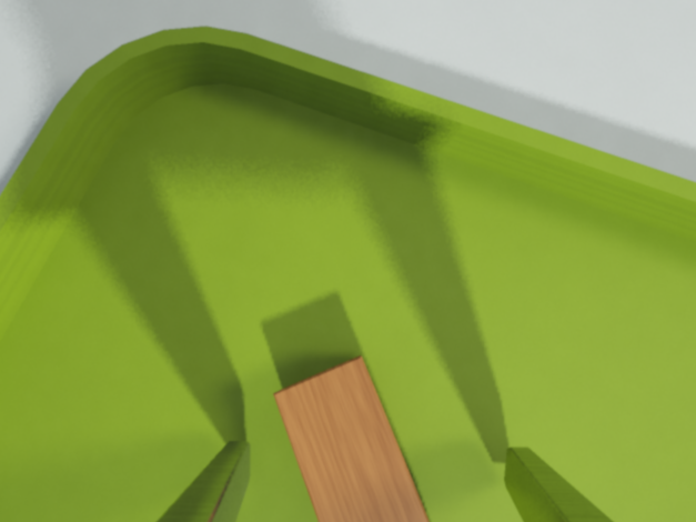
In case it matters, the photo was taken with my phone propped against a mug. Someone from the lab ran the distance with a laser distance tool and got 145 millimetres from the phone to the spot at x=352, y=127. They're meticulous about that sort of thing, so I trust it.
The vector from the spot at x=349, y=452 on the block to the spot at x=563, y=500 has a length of 52 millimetres.
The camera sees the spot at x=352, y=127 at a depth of 145 millimetres.
